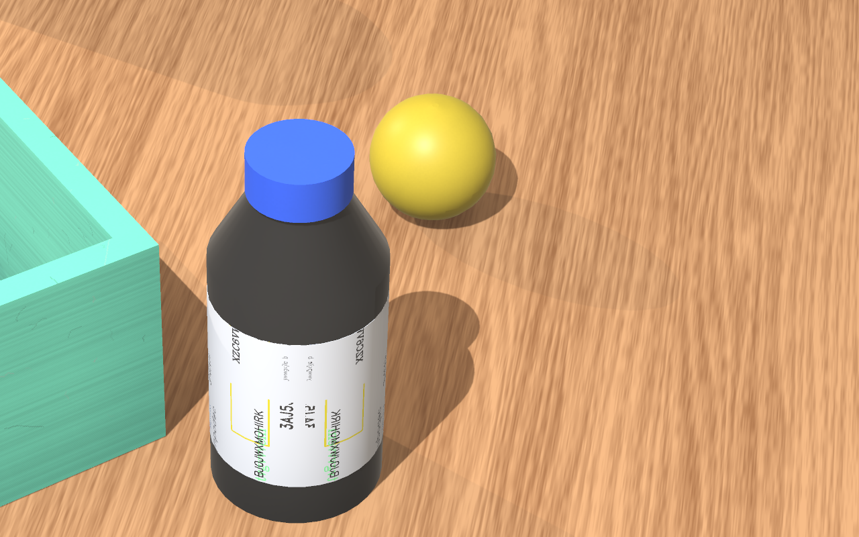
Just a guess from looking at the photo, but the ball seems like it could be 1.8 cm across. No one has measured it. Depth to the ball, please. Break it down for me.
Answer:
Physical span ≈ 4.2 cm
Opposite edges: (378, 189), (486, 124)
Span in the image = √((486 − 378)² + (189 − 124)²) = 126 px
Focal length ≈ 2430 px
Distance from the camera = focal length × physical span ÷ span in the image = 2430 × 4.2 ÷ 126 = 81.0 cm
